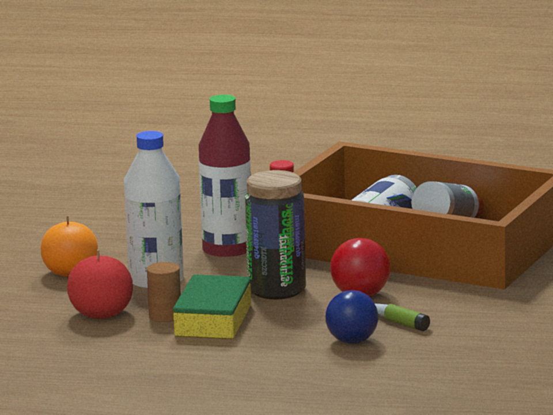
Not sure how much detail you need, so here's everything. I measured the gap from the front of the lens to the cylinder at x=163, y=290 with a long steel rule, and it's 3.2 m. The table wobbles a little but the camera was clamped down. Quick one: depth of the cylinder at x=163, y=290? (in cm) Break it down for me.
Depth: about 320.0 cm (your figure)
There's nothing to calculate: the depth is 320.0 cm.
